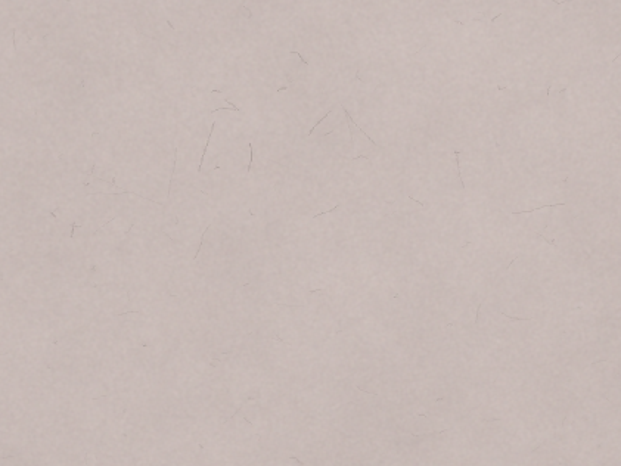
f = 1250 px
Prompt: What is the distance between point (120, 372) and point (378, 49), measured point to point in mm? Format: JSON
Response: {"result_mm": 67}

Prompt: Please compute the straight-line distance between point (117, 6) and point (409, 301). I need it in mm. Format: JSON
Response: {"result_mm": 65}

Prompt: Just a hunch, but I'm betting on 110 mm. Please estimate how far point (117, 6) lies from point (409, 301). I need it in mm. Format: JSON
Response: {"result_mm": 65}

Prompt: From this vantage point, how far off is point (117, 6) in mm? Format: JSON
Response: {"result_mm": 150}

